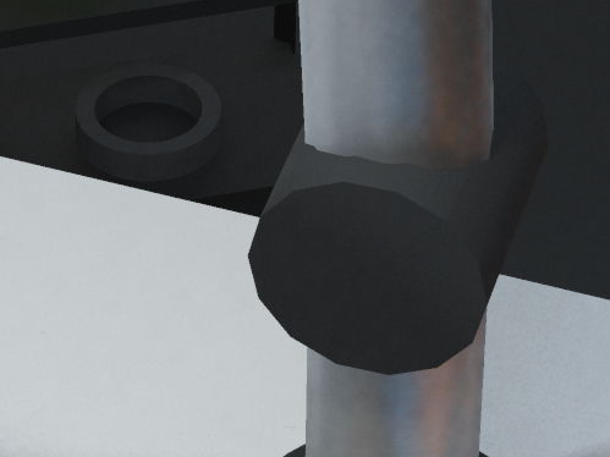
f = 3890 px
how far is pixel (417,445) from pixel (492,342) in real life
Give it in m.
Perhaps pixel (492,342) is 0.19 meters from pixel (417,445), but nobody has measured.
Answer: 0.21
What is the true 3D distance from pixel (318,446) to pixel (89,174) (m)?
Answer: 1.24
